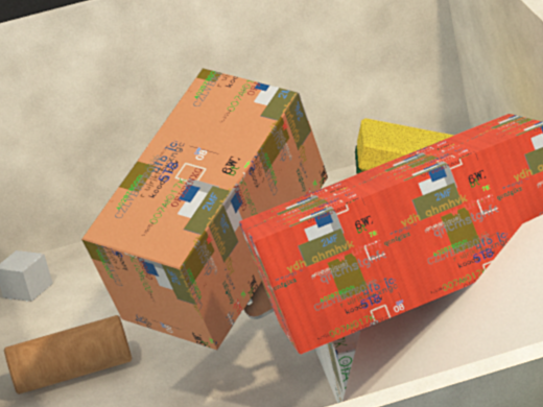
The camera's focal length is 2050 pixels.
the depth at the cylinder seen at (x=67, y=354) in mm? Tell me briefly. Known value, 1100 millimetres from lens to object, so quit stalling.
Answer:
1100 millimetres, as you mentioned.
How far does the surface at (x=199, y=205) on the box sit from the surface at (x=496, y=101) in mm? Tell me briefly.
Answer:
Straight line: 276 millimetres.
